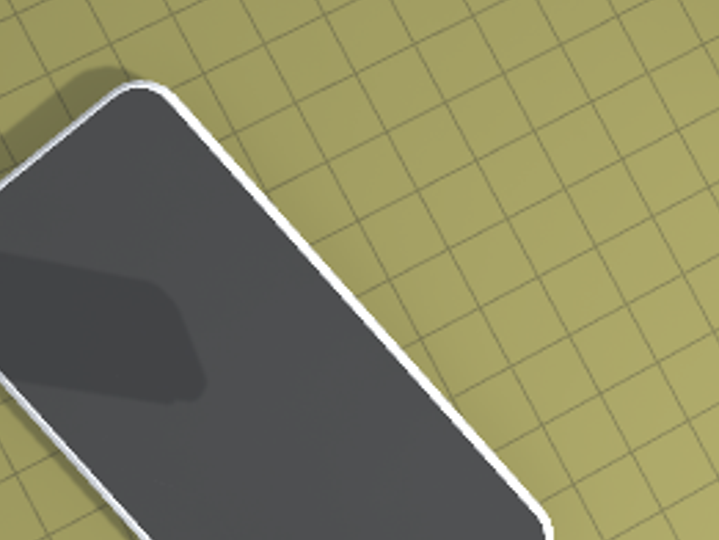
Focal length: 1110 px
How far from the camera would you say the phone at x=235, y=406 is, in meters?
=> 0.249 m.
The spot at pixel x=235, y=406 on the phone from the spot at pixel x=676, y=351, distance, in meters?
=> 0.101 m.
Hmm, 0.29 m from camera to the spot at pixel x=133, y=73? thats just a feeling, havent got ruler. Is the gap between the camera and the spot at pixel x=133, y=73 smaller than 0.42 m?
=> Yes.
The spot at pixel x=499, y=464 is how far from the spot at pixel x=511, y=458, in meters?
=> 0.008 m.
